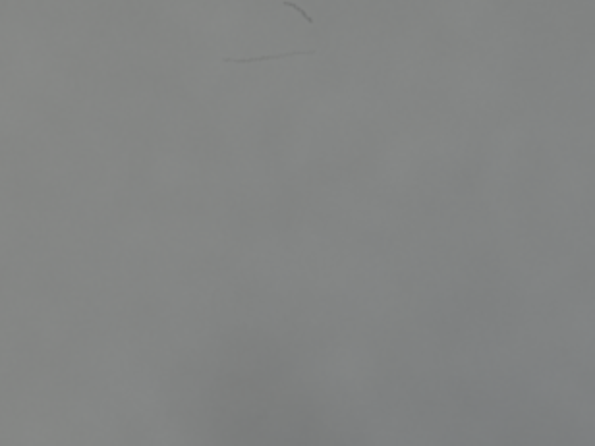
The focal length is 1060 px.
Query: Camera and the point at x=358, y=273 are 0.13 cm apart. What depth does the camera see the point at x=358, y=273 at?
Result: About 19.4 cm, going by the photo. Is 0.13 cm a typo?
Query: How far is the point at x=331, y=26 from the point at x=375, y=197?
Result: 3.2 cm
